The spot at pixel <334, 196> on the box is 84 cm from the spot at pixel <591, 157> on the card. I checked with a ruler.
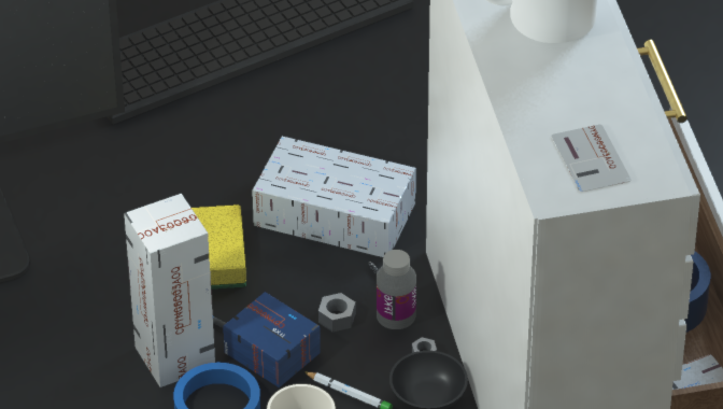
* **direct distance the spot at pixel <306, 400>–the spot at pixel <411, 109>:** 76 cm.
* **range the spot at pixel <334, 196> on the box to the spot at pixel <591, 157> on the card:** 84 cm.
